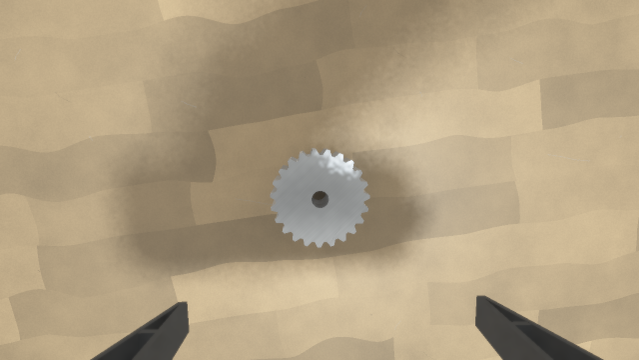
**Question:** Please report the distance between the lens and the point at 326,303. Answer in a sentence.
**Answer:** The scene depth at the point at 326,303 is 20.5cm.

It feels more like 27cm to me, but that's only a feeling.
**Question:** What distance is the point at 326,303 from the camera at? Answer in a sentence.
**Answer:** Measured from the camera, the point at 326,303 is 20.5cm away.

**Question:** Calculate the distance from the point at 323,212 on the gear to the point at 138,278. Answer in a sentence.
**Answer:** The distance from the point at 323,212 on the gear to the point at 138,278 is 12.1cm.

